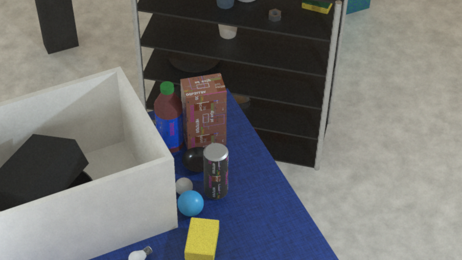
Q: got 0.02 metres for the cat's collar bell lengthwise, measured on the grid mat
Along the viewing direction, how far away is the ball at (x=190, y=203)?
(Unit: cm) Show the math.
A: Real size: about 5.5 cm
Edge pixels: (177, 203), (203, 203)
Apparent size = 203 - 177 = 26 px
Focal length: about 850 px
Distance = focal length * real size / apparent size = 850 * 5.5 / 26 = 179.8 cm
